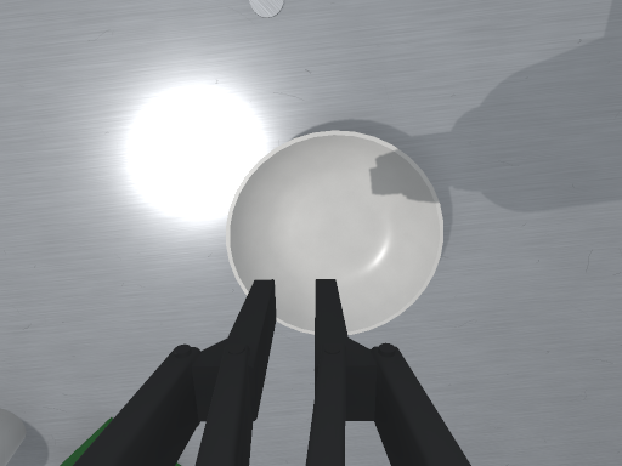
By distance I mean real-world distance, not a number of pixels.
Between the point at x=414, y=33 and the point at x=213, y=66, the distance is 15 centimeters.
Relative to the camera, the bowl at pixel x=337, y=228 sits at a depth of 33 centimeters.
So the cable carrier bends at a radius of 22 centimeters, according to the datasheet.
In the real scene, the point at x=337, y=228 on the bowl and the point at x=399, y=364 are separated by 23 centimeters, point to point.
